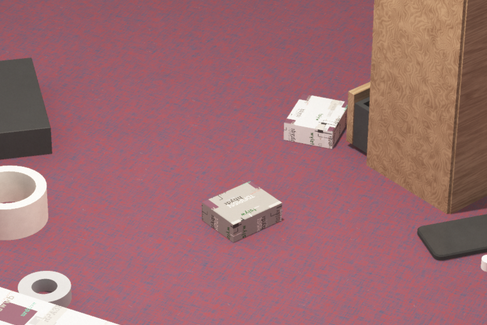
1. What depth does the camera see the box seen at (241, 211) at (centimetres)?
250 cm
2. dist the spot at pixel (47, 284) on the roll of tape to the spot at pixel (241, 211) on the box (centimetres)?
28 cm
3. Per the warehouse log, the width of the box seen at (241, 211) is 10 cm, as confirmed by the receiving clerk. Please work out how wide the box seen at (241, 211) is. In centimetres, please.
10 cm
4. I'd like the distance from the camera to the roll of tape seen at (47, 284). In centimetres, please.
262 cm
